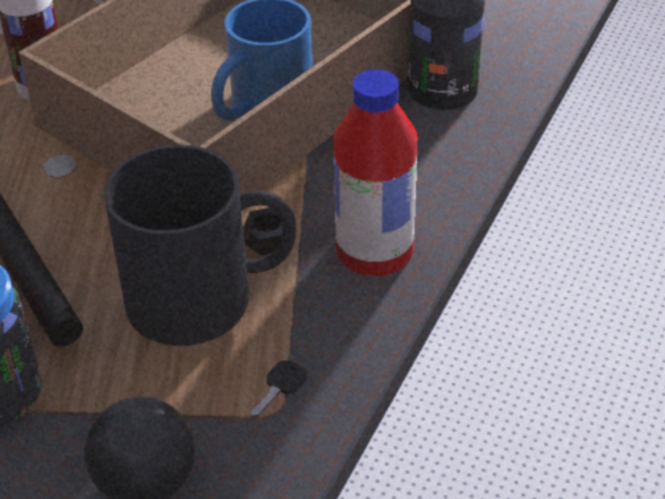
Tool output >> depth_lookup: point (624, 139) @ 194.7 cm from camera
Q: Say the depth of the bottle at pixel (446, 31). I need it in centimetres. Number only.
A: 79.7
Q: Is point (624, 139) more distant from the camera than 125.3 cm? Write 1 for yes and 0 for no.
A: 1
